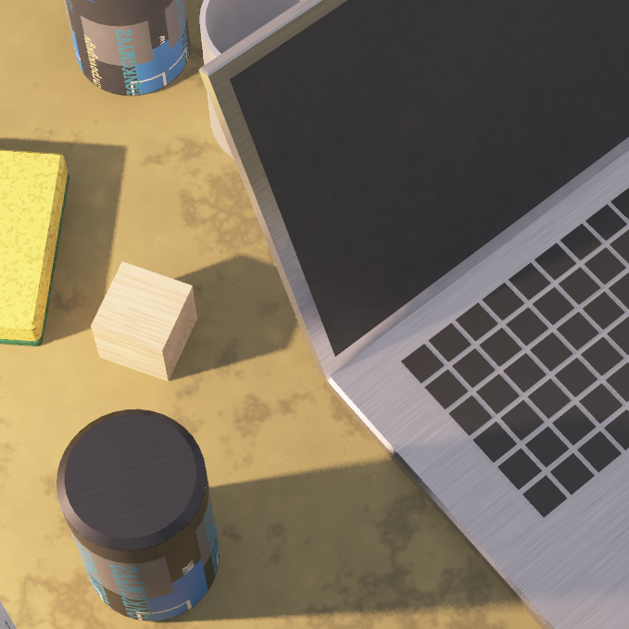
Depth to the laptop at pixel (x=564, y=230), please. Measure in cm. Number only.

94

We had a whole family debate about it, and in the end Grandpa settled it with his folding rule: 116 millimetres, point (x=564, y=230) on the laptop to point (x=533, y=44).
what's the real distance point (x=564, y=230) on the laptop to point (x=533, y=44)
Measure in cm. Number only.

11.6

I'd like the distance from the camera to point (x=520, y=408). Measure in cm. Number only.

89.6

